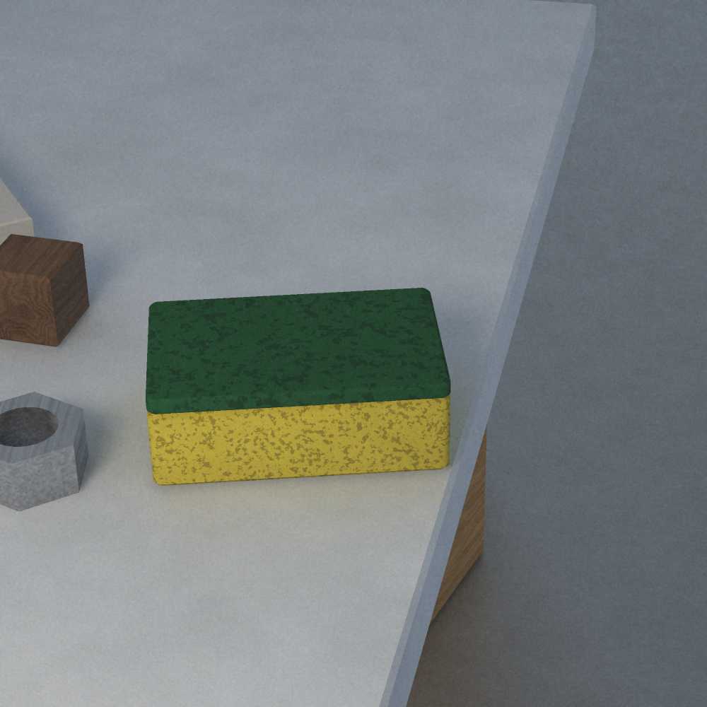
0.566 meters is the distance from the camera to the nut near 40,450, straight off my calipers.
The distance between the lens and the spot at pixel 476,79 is 0.858 meters.
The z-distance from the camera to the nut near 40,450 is 0.566 meters.
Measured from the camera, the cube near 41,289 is 0.642 meters away.
